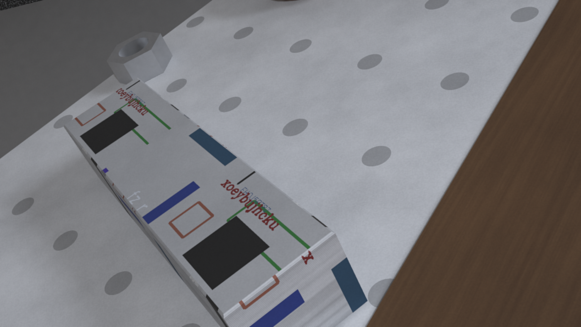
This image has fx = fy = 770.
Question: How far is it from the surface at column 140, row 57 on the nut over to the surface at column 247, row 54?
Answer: 7 centimeters

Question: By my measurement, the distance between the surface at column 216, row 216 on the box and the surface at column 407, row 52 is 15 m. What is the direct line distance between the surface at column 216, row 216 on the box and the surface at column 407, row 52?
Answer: 15 m can't be right. It looks like about 15 centimeters.

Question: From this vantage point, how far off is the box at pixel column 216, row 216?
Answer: 28 centimeters

